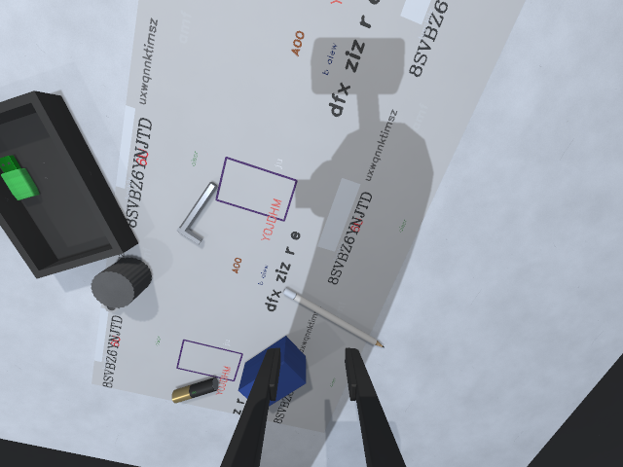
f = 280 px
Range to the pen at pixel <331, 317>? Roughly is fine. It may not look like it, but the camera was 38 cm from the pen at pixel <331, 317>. 38 cm.
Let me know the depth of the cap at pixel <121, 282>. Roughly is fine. 32 cm.
